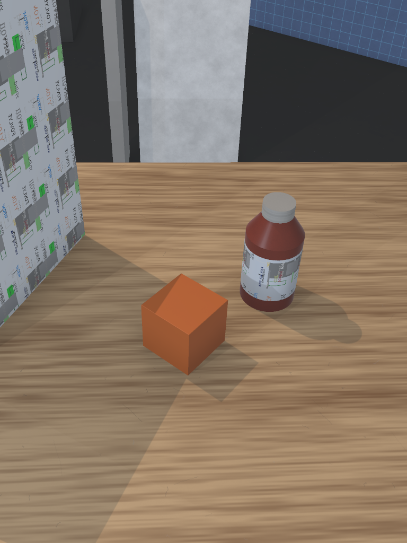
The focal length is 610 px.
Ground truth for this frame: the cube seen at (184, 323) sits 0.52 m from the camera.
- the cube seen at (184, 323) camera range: 0.52 m
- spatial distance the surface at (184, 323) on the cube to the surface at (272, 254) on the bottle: 0.107 m
